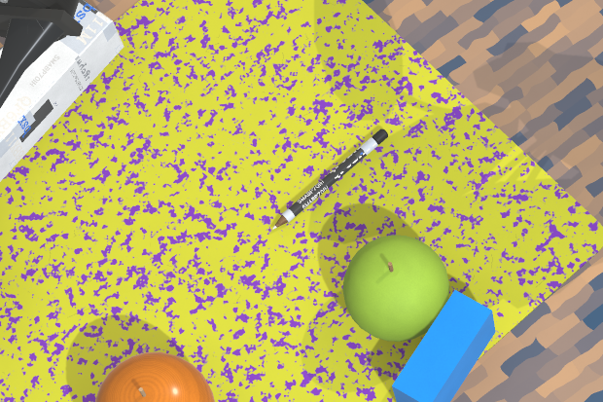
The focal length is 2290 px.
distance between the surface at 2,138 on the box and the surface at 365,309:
0.27 metres
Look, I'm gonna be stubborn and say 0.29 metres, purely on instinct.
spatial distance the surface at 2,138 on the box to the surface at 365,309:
0.27 metres
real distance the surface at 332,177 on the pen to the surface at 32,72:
0.21 metres
